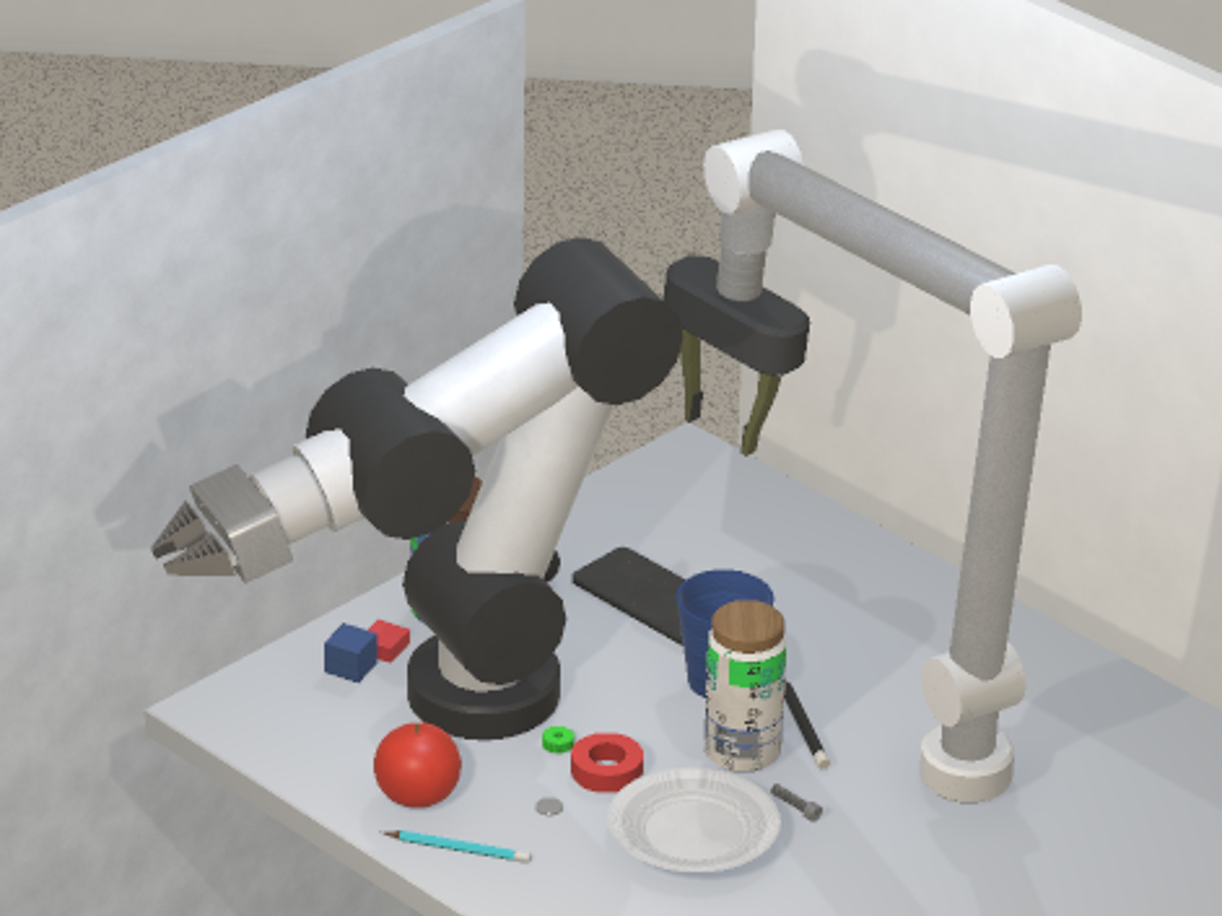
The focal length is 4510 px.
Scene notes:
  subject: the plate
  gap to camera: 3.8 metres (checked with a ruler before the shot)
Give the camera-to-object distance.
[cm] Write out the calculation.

Distance = 380.0 cm (your figure)
So the depth is 380.0 cm.
